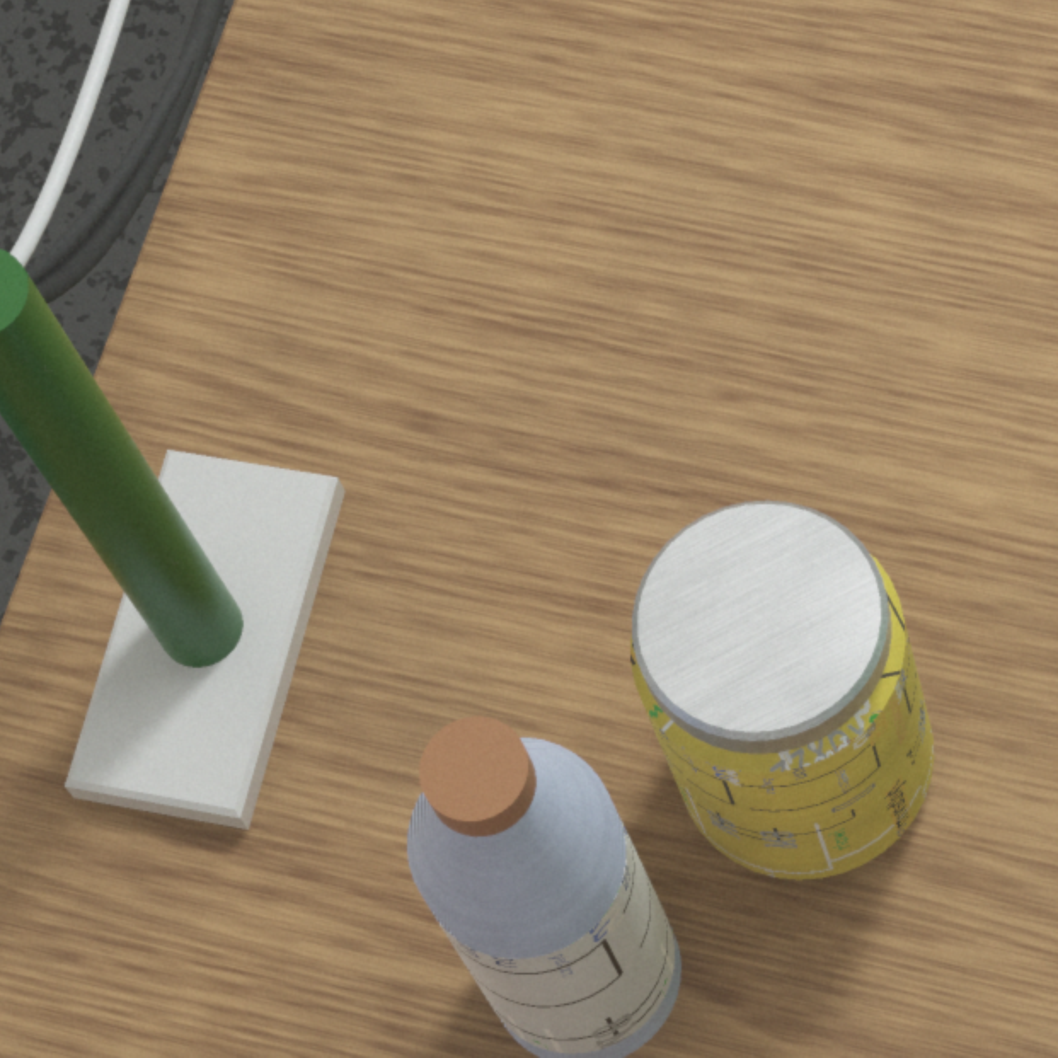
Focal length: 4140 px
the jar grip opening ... 3.1 in
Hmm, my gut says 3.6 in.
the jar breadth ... 3.1 in
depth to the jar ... 46.6 in
